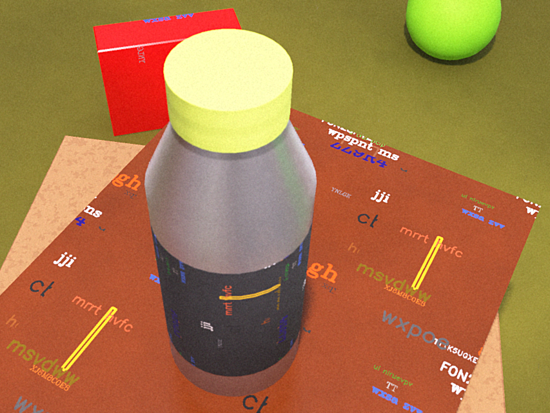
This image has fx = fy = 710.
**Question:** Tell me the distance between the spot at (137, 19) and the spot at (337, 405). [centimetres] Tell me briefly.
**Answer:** Around 41 cm.

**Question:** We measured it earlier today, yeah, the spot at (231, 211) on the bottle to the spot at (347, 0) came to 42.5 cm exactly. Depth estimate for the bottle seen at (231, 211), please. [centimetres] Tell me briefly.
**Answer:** 16.2 cm from the camera.

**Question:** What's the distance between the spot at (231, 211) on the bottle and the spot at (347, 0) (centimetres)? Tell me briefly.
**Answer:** The stated value is 42.5 cm.

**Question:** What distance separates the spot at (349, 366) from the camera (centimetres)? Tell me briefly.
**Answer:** Depth: 23.5 cm.

